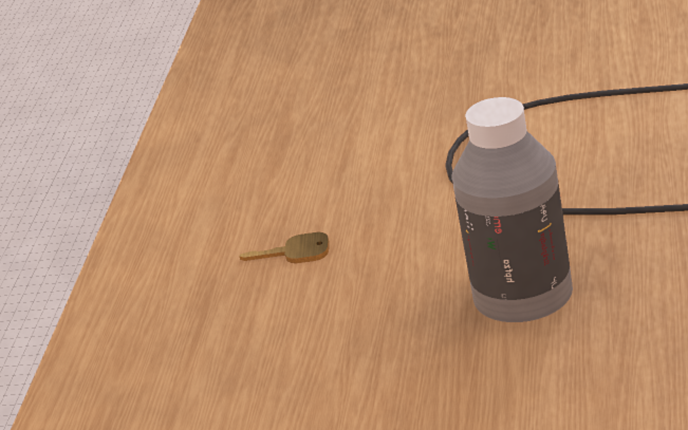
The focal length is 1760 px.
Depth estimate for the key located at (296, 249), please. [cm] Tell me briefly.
Estimated at 103.7 cm.
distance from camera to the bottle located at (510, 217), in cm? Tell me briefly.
About 90.6 cm.
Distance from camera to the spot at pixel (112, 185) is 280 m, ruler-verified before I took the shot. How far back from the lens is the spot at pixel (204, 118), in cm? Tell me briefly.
120.9 cm.
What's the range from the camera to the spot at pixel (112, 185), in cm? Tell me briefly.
280 m can't be right. It looks like about 278.1 cm.
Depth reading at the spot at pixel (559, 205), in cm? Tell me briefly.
It's about 92.4 cm away.
